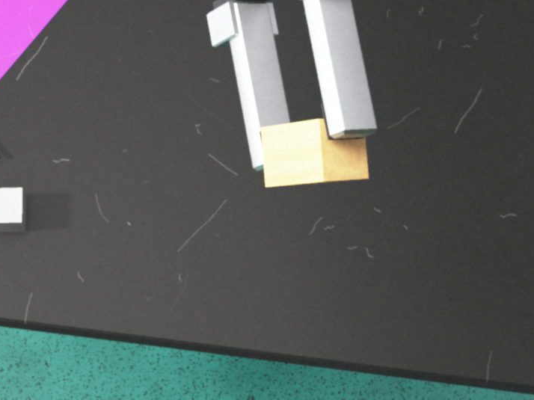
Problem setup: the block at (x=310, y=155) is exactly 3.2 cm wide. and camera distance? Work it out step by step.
Actual size = 3.2 cm (as stated)
Endpoints: (312, 120), (317, 183)
Size in the image = √((317 - 312)² + (183 - 120)²) = 63 px
Focal length ≈ 1520 px
Distance = focal length · actual size / size in the image = 1520 · 3.2 / 63 = 77.2 cm
